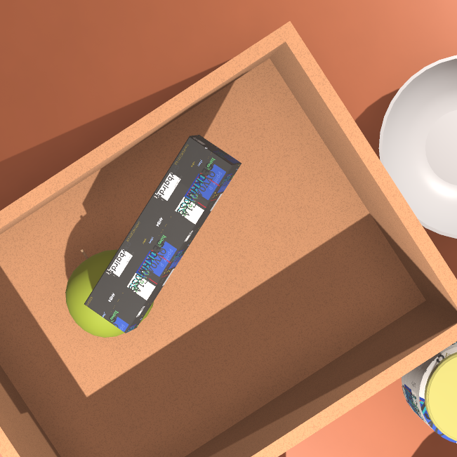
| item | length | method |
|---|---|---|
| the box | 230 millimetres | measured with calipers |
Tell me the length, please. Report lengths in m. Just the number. 0.23
